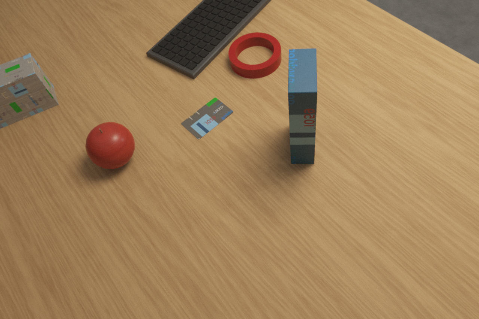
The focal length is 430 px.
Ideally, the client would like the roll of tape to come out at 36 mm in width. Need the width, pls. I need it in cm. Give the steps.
Distance ≈ 83.0 cm
Endpoints: (229, 57), (281, 53)
Size in the image = sqrt((281 - 229)^2 + (57 - 53)^2) = 52 px
True size = distance * size in the image / focal length = 83.0 * 52 / 430 = 10.0 cm
